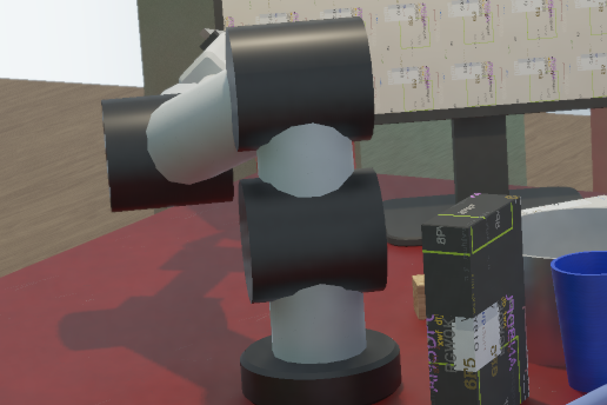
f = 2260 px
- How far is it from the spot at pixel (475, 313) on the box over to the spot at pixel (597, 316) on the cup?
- 0.13m.
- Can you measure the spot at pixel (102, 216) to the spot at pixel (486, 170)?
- 3.76m.
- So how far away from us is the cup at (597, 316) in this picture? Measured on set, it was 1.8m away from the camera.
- 1.8m.
